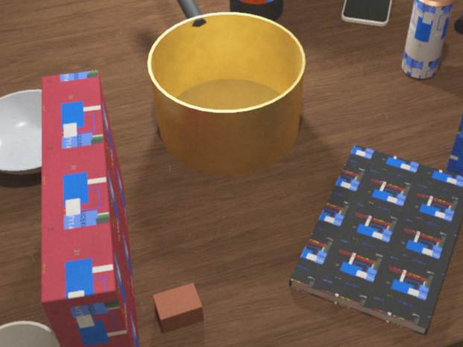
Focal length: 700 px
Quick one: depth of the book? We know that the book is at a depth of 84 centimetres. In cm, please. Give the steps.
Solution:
Distance from the camera = 84.0 cm (as stated)
Answer: 84.0 cm
